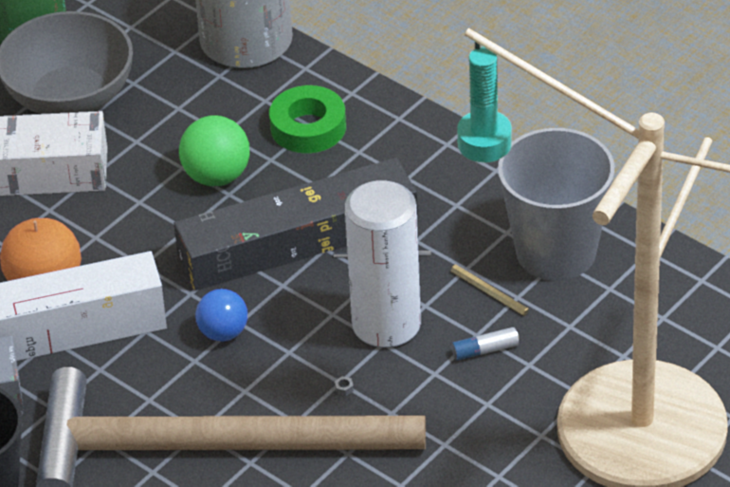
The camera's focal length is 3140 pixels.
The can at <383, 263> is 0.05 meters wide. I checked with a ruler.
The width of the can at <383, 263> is 0.05 meters.
